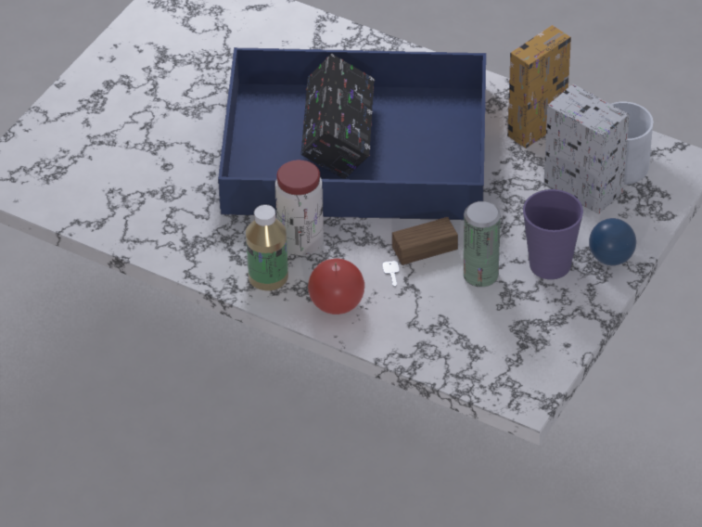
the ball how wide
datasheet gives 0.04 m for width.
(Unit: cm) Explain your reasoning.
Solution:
True size ≈ 4.0 cm (your figure)
So the width is 4.0 cm.
